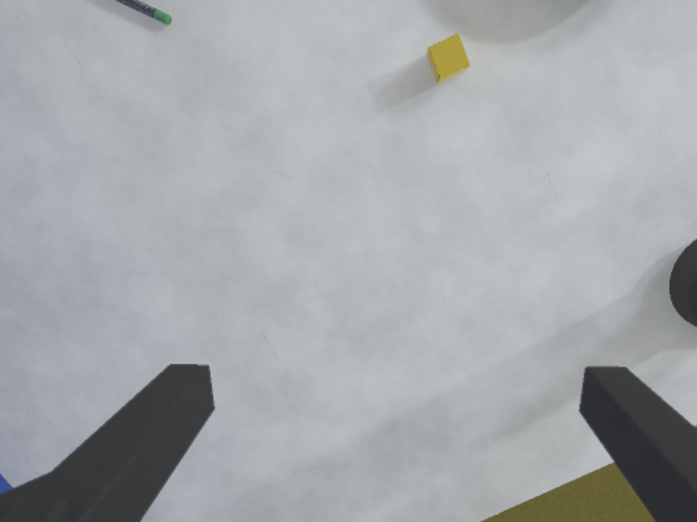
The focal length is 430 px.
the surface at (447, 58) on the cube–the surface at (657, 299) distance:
27 cm.
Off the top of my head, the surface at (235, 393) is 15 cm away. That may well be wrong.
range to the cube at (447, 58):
30 cm.
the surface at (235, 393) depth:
41 cm.
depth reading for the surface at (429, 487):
41 cm.
